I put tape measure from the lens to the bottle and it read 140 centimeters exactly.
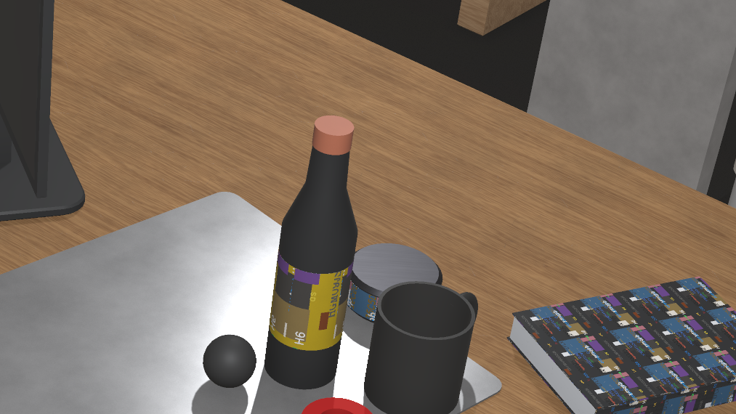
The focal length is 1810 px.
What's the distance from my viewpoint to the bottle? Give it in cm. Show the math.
Distance = 140.0 cm (from the question)
There's nothing to calculate: the depth is 140.0 cm.
